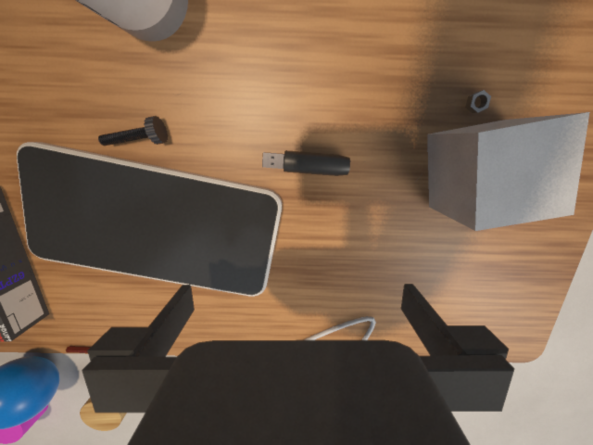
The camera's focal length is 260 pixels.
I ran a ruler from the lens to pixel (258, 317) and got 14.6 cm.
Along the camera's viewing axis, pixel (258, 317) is 14.6 cm out.
